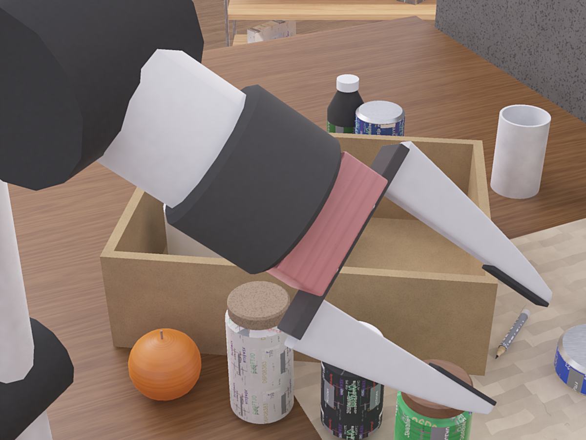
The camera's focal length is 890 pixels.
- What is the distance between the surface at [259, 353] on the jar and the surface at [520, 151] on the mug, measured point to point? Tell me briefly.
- About 54.3cm, straight-line.
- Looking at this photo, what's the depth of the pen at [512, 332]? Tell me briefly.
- 97.8cm from the camera.
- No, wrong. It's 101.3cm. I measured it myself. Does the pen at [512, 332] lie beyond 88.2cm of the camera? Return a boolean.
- True
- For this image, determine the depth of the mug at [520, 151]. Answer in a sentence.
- The depth is 123.5cm.
